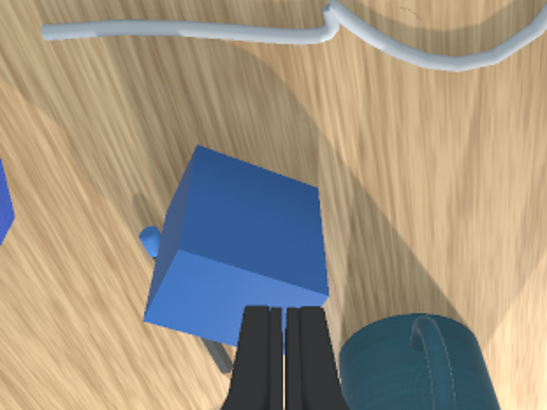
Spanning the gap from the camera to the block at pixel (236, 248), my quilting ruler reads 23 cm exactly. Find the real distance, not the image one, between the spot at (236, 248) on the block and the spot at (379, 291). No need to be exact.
Approximately 13 cm

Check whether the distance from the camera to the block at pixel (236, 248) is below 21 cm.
No

